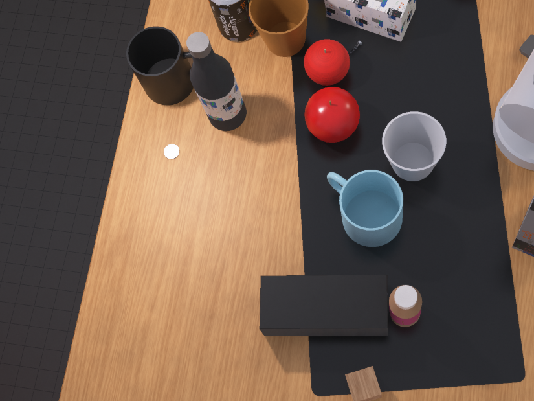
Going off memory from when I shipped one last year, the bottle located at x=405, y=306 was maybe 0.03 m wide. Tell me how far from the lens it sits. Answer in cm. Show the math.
Physical span ≈ 4.3 cm
Opposite edges: (389, 306), (421, 306)
Span in pixels = 421 − 389 = 32 px
Focal length ≈ 930 px
Depth = focal length × physical span / span in pixels = 930 × 4.3 / 32 = 125.0 cm
